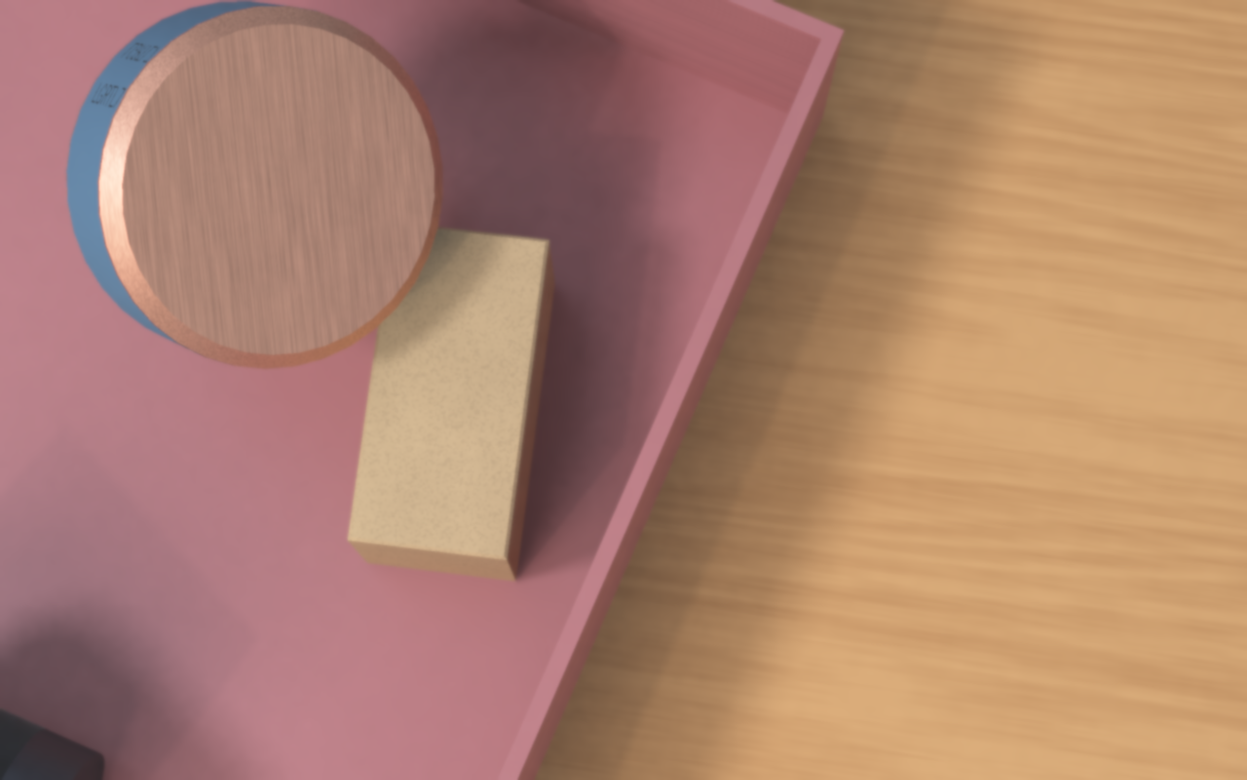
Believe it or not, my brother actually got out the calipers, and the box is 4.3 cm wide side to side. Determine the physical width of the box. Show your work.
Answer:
True span = 4.3 cm (from the question)
So the width is 4.3 cm.
